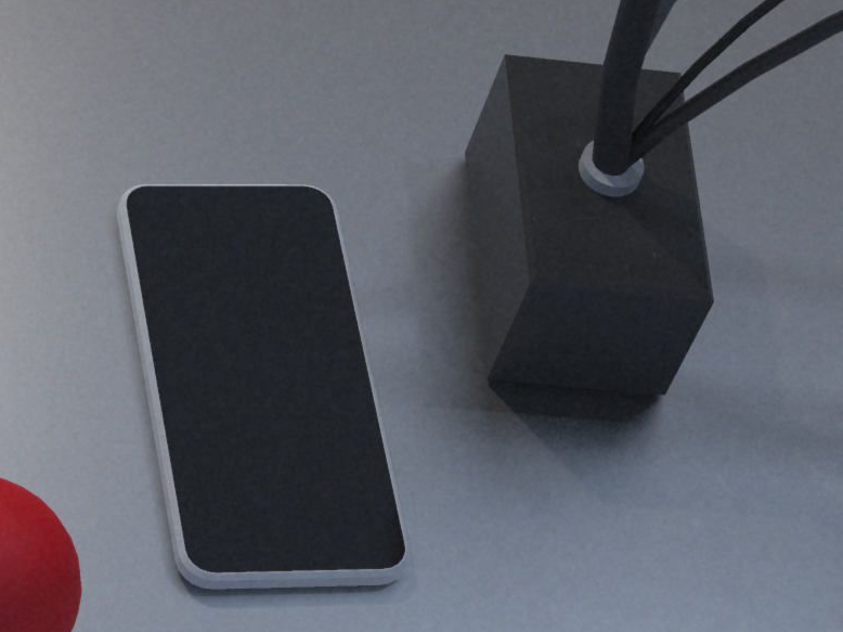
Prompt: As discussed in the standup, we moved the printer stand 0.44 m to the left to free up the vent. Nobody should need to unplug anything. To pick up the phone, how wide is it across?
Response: 0.077 m.

